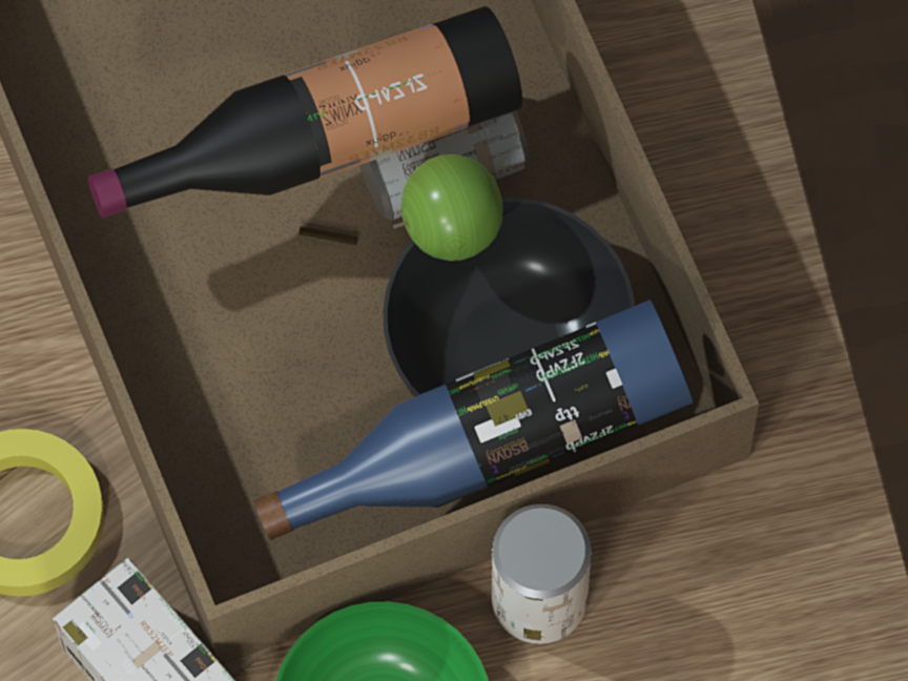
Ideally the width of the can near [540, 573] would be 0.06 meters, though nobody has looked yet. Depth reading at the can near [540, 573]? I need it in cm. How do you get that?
True size: about 6.5 cm
Edge pixels: (492, 574), (589, 574)
Apparent size = 589 - 492 = 97 px
Focal length: about 4750 px
Distance = focal length * true size / apparent size = 4750 * 6.5 / 97 = 318.3 cm
